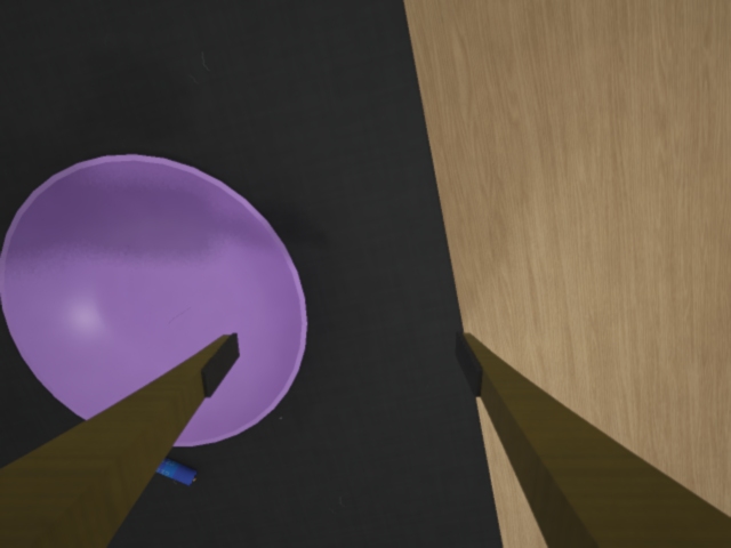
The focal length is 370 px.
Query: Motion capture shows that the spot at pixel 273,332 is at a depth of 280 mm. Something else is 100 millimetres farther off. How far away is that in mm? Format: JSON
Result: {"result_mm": 380}
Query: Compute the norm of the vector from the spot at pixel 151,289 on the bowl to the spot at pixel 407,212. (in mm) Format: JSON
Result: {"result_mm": 206}
